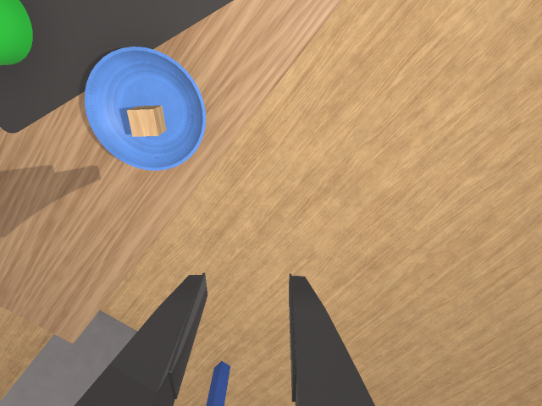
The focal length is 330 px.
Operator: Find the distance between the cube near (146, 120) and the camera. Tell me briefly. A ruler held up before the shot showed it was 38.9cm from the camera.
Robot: Depth: 38.9cm.
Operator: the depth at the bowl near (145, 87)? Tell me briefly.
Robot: That's 40.4cm.
